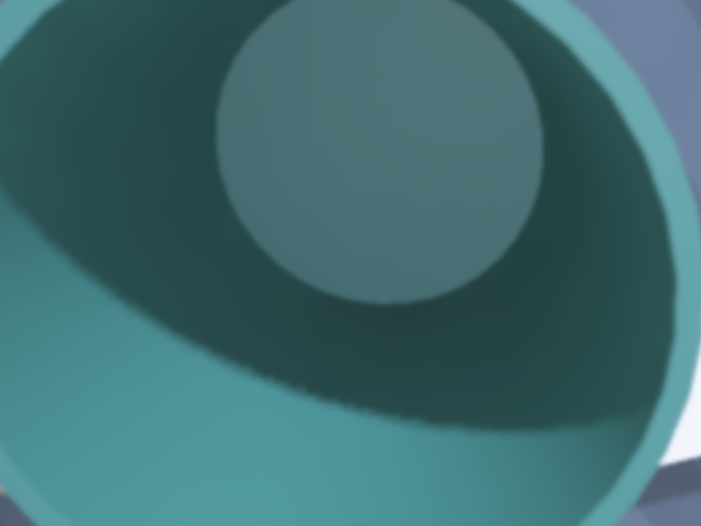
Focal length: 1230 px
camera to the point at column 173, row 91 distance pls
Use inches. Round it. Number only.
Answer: 7
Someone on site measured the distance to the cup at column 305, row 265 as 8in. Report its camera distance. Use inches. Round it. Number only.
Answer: 8
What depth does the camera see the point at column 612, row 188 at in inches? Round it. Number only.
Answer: 6
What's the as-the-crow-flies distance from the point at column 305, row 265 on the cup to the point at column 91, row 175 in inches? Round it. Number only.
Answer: 2
